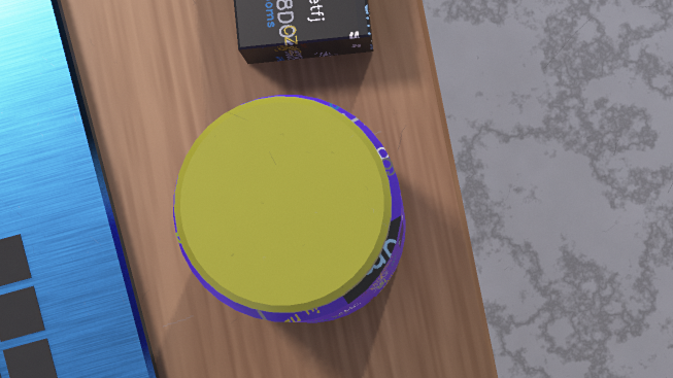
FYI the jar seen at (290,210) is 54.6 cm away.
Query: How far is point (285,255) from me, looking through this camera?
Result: That's 54.5 cm.
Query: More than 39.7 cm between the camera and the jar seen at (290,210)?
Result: Yes
